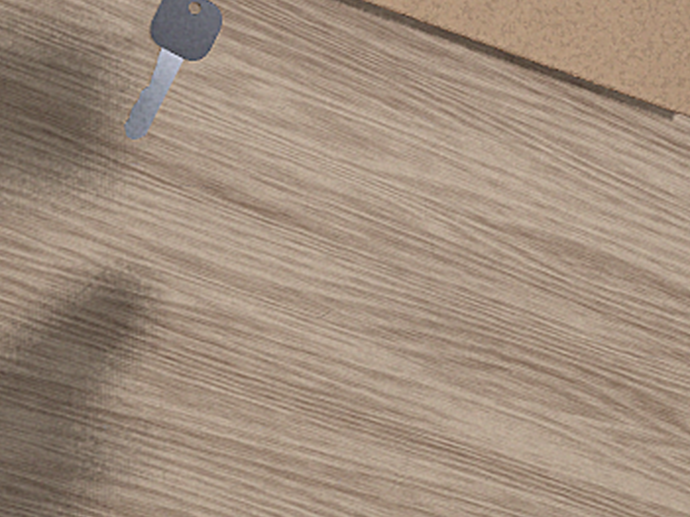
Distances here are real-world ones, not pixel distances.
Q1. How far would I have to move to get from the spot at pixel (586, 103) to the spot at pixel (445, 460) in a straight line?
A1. Roughly 14.1 cm.

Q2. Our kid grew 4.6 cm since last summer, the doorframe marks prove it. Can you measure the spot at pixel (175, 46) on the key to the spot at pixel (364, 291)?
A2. Roughly 10.5 cm.

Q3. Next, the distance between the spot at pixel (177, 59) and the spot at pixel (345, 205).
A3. Roughly 7.4 cm.

